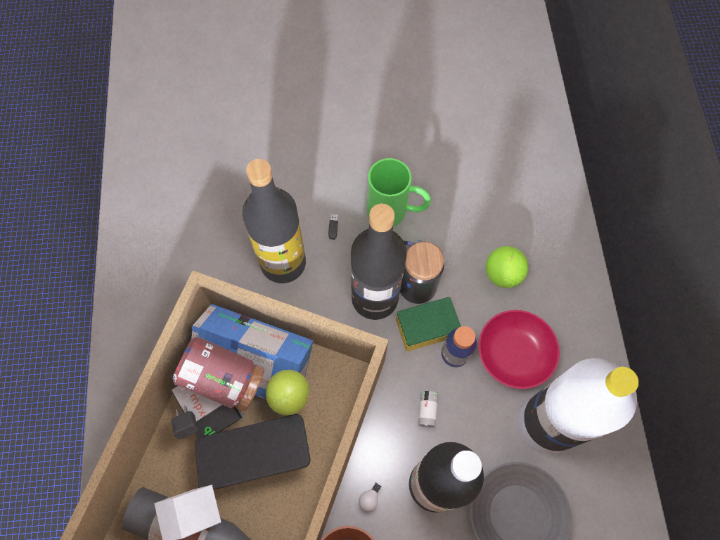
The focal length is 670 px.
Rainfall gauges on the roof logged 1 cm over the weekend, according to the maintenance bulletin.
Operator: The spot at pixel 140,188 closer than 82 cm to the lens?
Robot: No
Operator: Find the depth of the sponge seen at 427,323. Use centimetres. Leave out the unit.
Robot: 102
